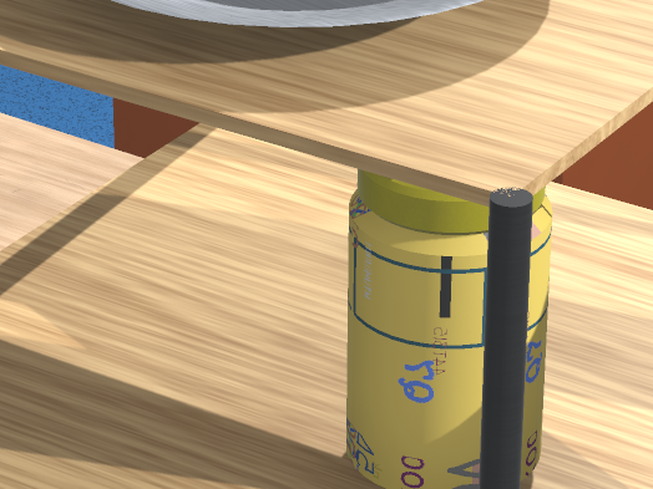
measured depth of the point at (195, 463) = 100 centimeters
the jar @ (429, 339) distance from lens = 94 centimeters
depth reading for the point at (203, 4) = 90 centimeters
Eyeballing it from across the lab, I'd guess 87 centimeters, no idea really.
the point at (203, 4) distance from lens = 90 centimeters
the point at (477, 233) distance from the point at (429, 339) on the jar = 4 centimeters
